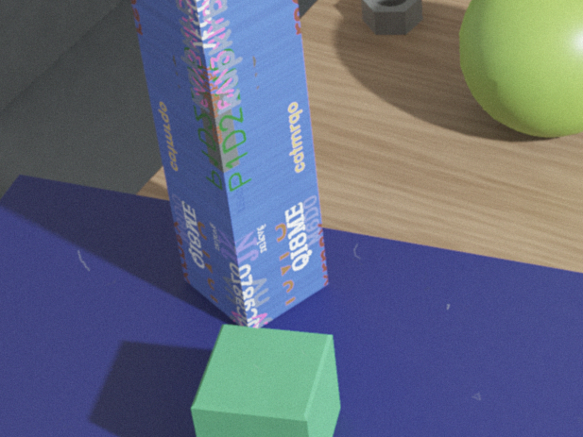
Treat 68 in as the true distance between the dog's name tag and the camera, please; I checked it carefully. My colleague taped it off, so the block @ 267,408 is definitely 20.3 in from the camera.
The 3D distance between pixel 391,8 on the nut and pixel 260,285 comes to 8.1 in.
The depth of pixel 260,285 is 23.2 in.
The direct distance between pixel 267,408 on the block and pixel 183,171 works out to 4.1 in.
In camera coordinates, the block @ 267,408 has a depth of 20.3 in.
